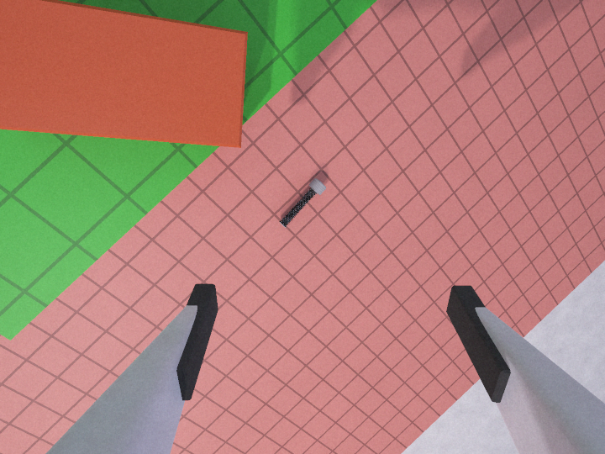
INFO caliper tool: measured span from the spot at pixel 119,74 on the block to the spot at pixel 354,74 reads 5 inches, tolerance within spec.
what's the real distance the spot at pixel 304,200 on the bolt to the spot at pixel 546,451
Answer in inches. 6.7
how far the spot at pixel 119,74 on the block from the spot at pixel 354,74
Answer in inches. 5
